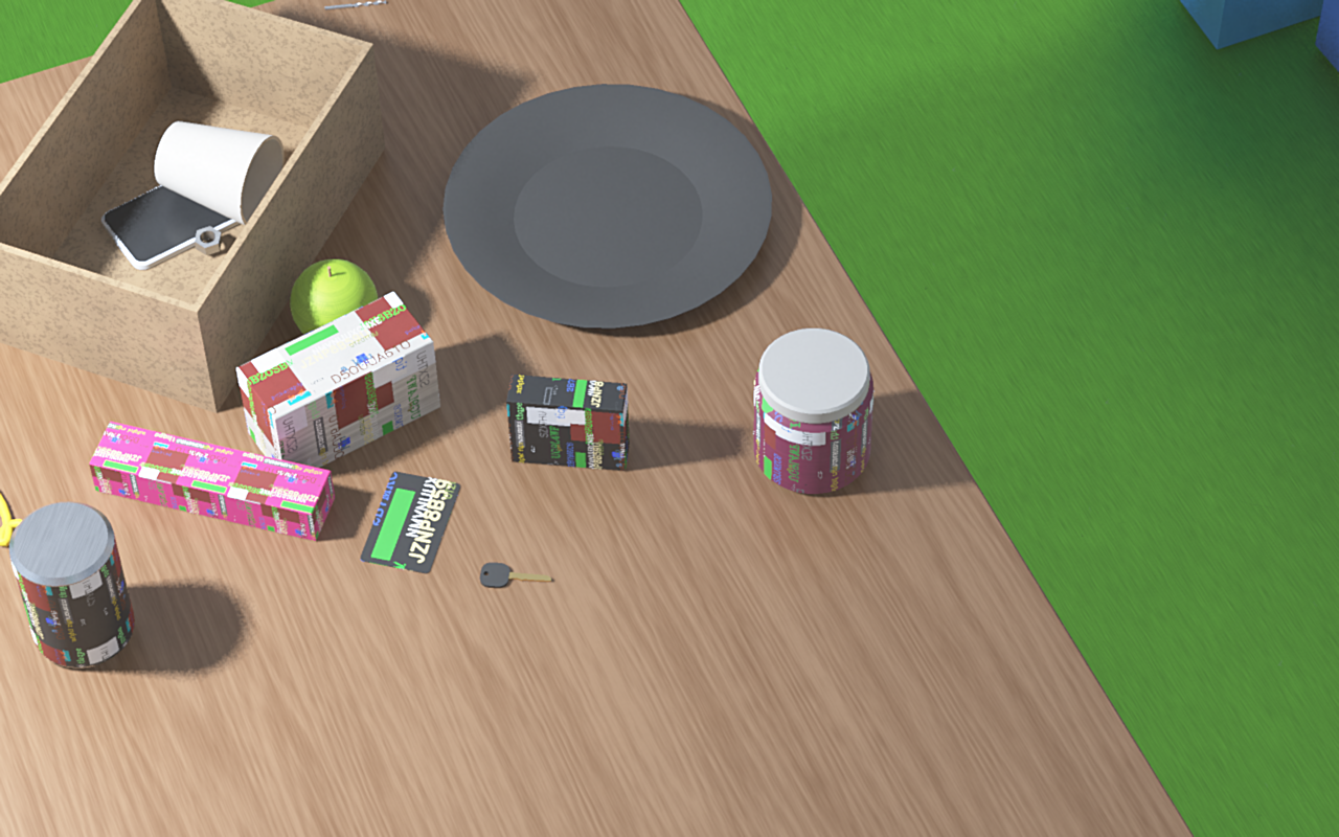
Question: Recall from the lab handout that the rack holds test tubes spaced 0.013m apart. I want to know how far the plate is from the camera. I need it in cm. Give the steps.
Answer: Real span ≈ 26.2 cm
Edges: (444, 205), (771, 205)
Span in pixels = 771 − 444 = 327 px
Focal length ≈ 3310 px
Depth = focal length × real span / span in pixels = 3310 × 26.2 / 327 = 265.2 cm
